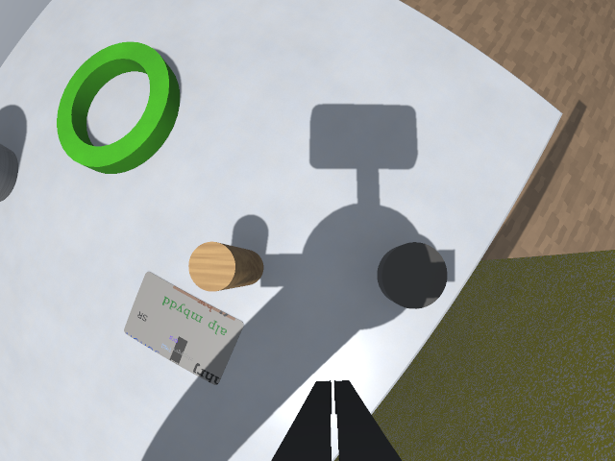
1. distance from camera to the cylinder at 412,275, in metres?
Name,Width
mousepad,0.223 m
0.241 m
